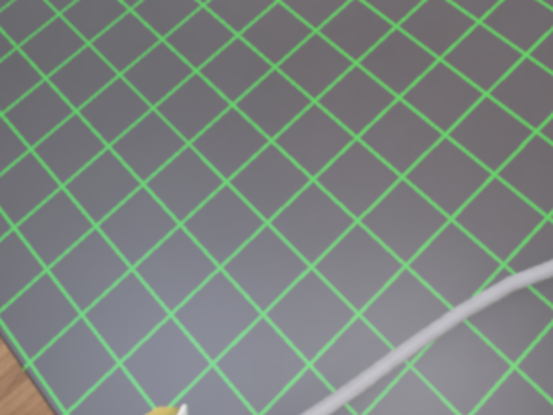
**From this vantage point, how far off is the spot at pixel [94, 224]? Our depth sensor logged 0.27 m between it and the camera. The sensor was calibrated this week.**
0.27 m

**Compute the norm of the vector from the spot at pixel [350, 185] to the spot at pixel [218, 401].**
0.099 m

